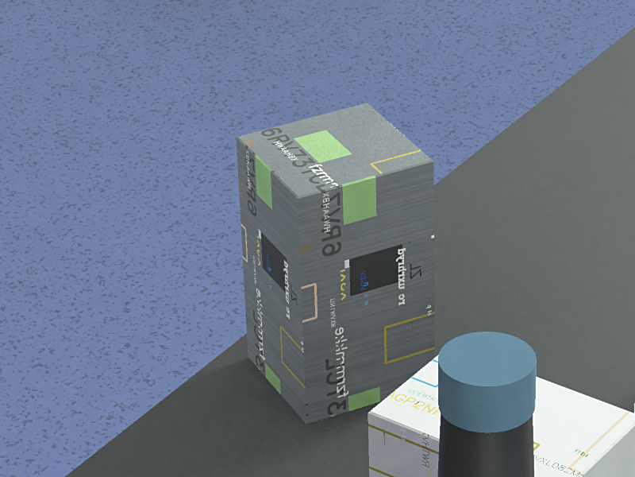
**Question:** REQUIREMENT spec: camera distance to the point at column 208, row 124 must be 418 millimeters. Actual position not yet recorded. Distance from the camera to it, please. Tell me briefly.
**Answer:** Around 3261 millimeters.

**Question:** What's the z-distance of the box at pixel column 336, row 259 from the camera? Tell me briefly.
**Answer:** Close to 1163 millimeters.

